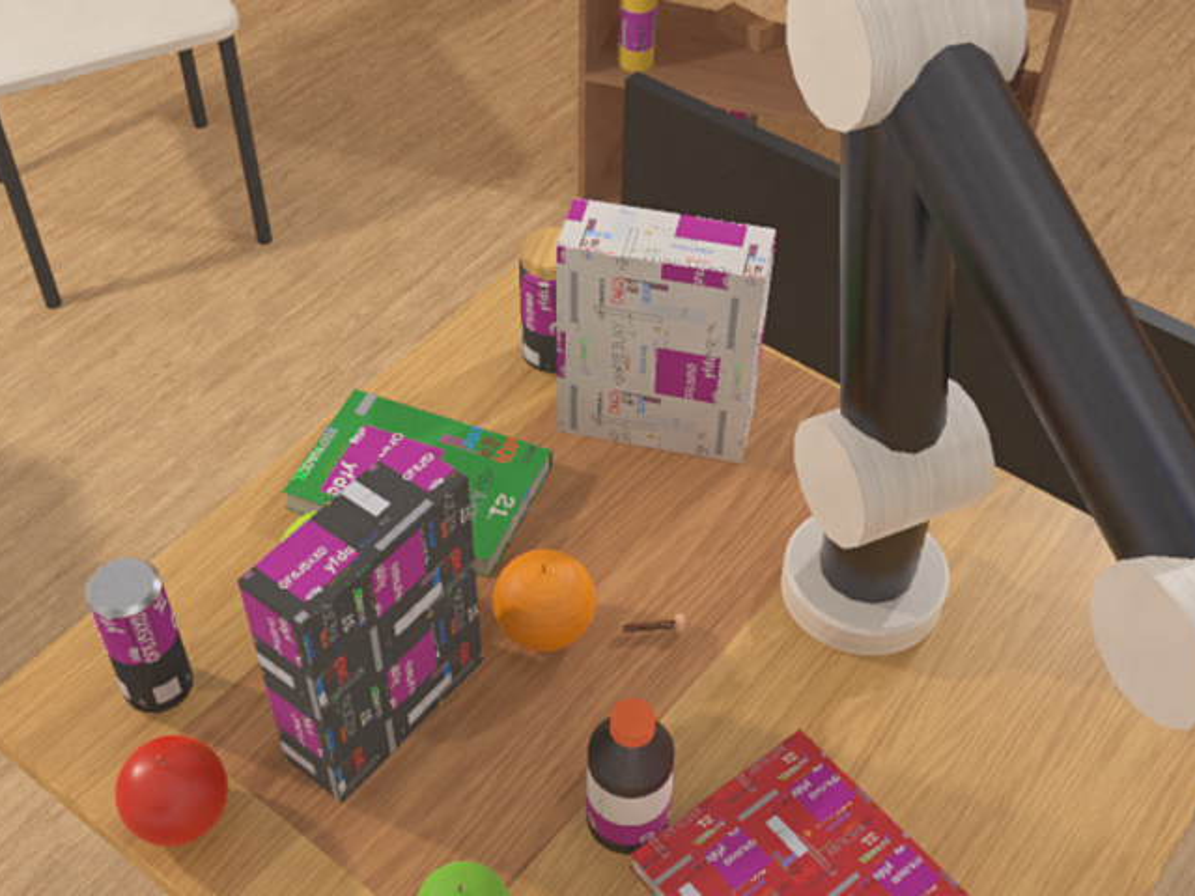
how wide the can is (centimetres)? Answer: 5.1 centimetres.
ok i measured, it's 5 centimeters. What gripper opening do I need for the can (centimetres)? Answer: 5 centimetres.
